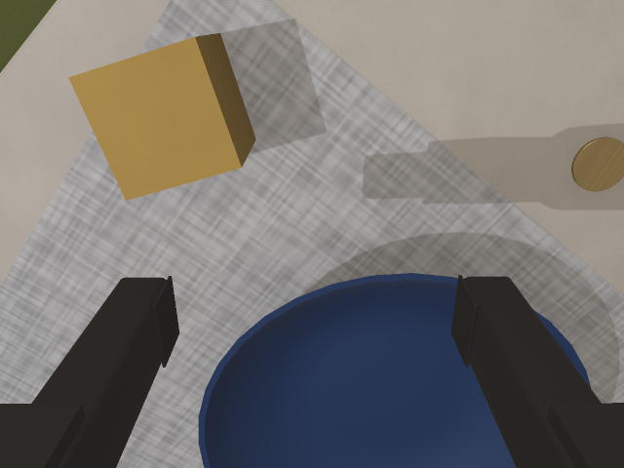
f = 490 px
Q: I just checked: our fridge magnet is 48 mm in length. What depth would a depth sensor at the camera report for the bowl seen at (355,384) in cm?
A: About 26.3 centimetres.
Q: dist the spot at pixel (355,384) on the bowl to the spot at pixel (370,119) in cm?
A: About 14 centimetres.
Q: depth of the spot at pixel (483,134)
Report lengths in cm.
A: About 21.3 centimetres.
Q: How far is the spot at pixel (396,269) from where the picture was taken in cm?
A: About 24 centimetres.
